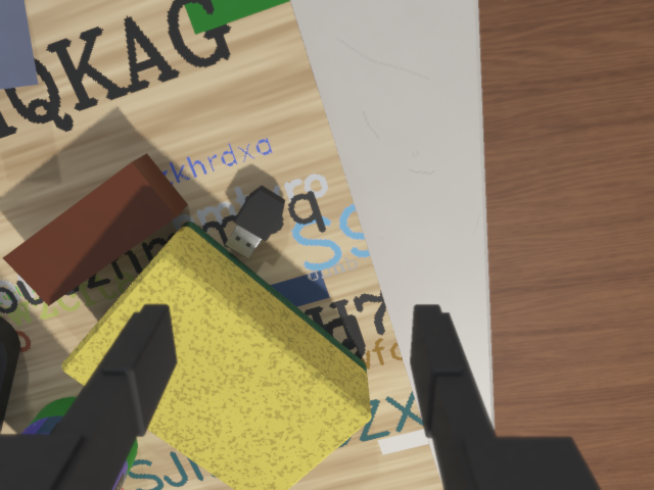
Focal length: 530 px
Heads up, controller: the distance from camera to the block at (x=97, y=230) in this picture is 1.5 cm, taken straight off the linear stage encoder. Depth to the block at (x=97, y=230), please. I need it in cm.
That 1.5 cm doesn't fit this picture. I'd estimate 21.8 cm.
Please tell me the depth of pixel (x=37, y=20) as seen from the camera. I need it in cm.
20.7 cm
